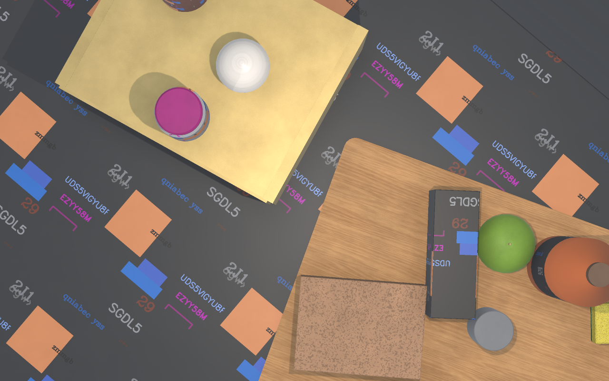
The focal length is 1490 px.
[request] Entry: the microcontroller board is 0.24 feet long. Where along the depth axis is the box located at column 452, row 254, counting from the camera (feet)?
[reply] ~6.7 feet
